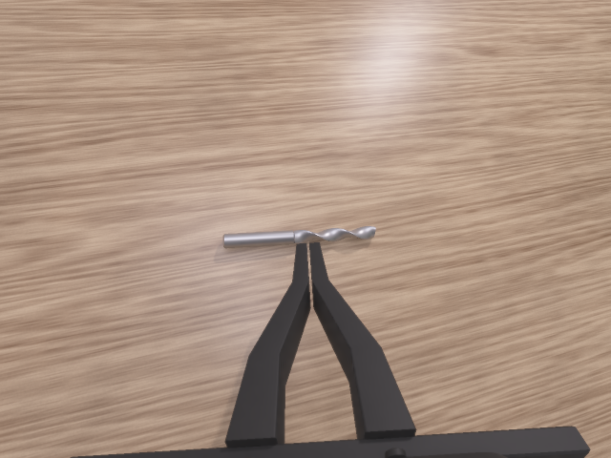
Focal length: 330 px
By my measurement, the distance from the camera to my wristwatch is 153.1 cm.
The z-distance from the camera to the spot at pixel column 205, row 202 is 18.2 cm.
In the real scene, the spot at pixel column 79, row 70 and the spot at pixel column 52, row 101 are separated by 2.6 cm, point to point.
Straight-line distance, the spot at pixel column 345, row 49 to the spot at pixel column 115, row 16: 15.4 cm.
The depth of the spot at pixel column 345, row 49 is 23.6 cm.
